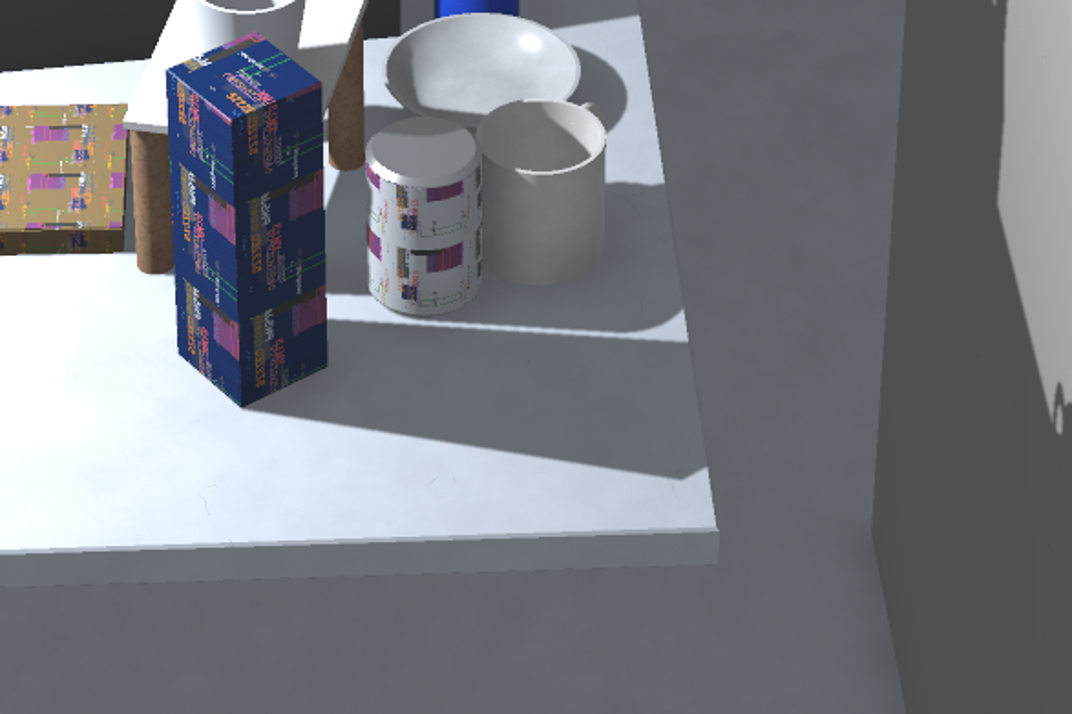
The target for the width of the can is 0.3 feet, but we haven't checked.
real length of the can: 0.4 feet
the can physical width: 0.2 feet
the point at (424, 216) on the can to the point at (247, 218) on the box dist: 0.5 feet
